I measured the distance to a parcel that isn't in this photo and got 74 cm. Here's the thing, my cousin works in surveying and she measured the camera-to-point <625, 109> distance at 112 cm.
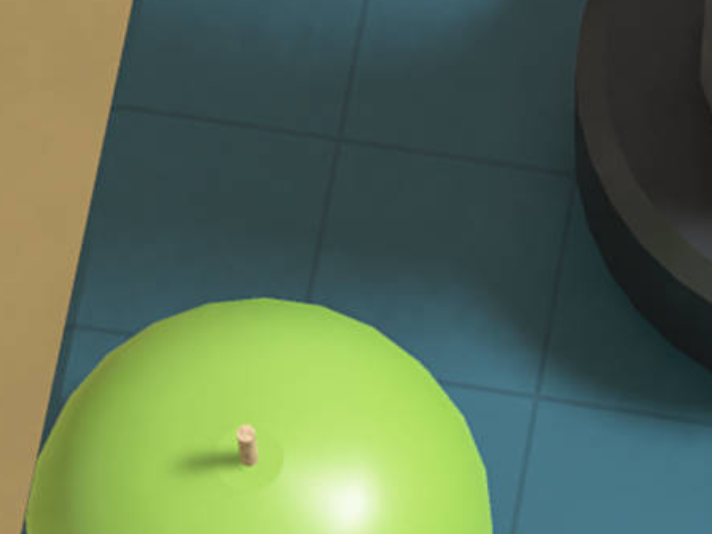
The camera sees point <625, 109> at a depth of 112 cm.
